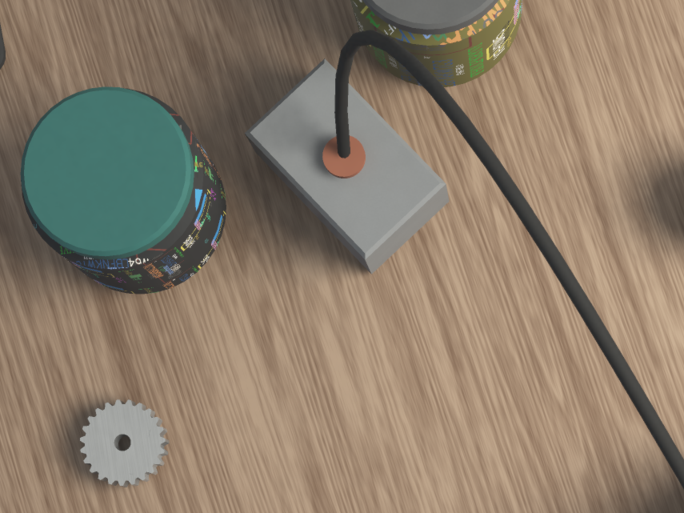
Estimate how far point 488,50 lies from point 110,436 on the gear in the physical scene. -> 264 mm.
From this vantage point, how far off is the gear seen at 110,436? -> 1223 mm.
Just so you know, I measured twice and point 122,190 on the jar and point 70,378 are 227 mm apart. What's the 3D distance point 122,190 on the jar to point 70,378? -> 227 mm.
